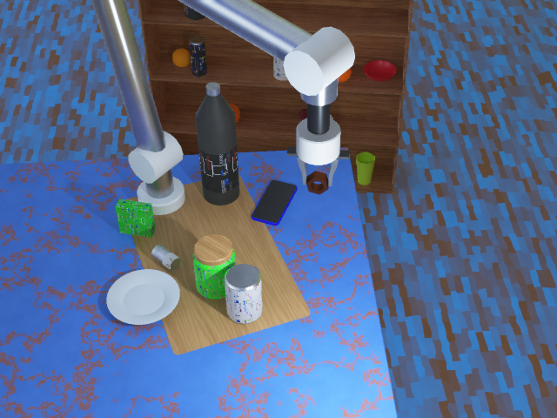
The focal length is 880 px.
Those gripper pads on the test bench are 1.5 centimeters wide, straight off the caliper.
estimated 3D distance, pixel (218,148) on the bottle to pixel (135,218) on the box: 24 centimeters
